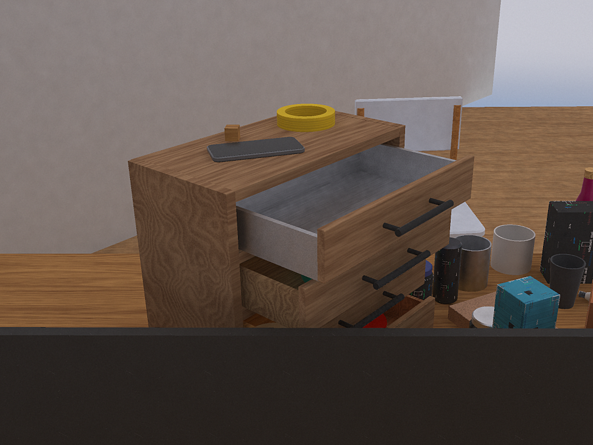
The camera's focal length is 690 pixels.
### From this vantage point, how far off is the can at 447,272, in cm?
140.2 cm

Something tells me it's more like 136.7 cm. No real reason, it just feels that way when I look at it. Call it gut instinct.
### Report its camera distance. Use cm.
140.2 cm

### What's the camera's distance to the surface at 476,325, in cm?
118.5 cm

